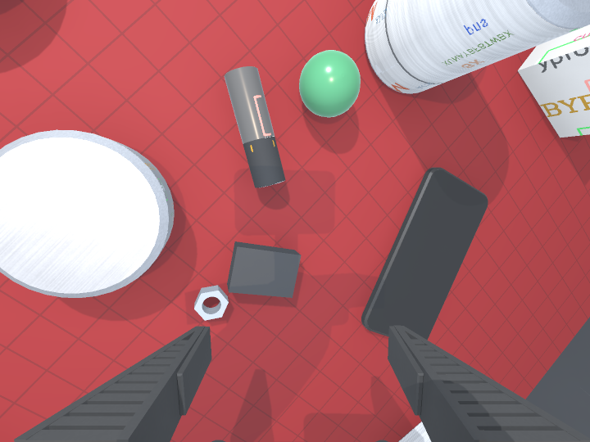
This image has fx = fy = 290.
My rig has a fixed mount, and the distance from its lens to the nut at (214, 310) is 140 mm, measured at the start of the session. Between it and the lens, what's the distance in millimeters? 140 millimeters
